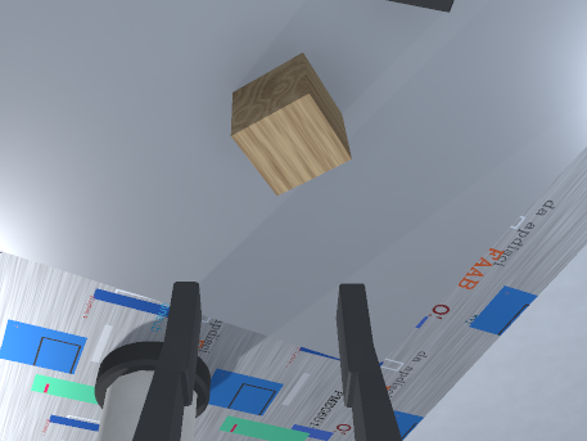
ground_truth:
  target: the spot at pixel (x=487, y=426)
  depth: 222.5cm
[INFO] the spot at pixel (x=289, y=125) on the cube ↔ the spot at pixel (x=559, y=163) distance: 19.8cm
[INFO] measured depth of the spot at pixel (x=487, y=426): 222.5cm
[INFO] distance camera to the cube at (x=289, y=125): 35.1cm
